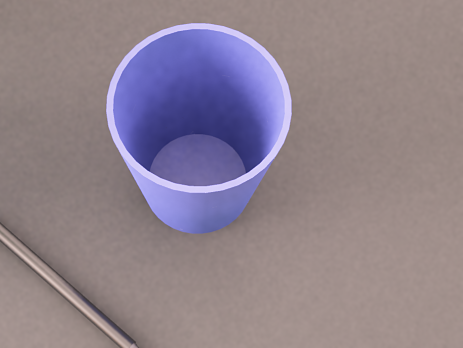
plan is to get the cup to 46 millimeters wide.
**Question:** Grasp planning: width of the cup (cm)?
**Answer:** 8.4 cm

